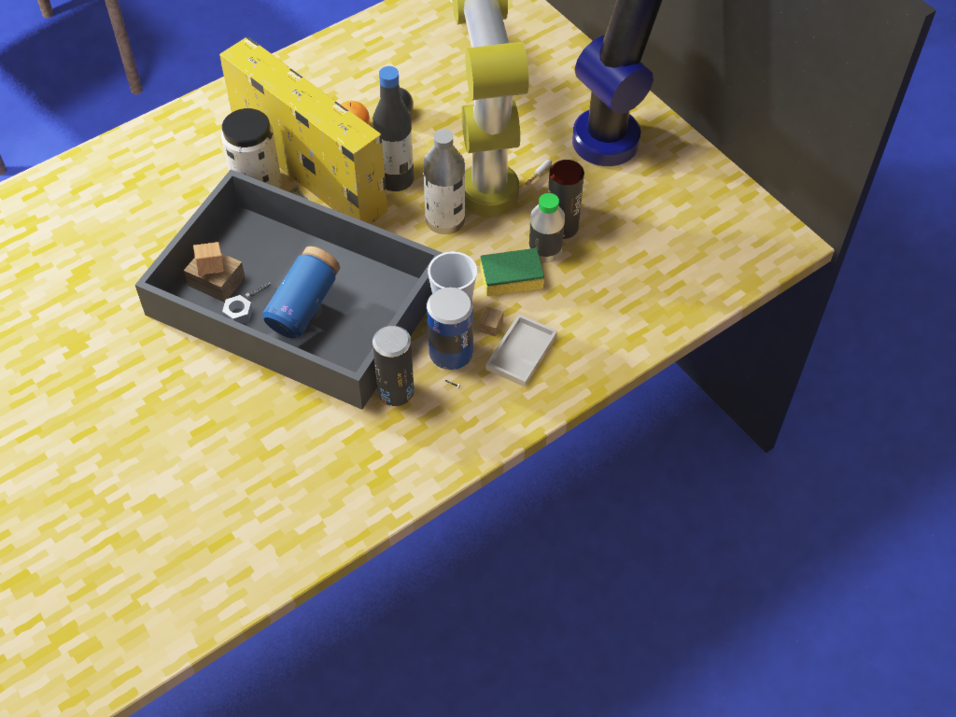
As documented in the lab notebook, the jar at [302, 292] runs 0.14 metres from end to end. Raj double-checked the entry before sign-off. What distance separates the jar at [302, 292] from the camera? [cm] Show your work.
Actual size = 14.0 cm (your figure)
Edge pixels: (276, 332), (326, 252)
Apparent size = sqrt((326 - 276)^2 + (332 - 252)^2) = 94 px
Focal length: about 1300 px
Depth = focal length * actual size / apparent size = 1300 * 14.0 / 94 = 193.6 cm
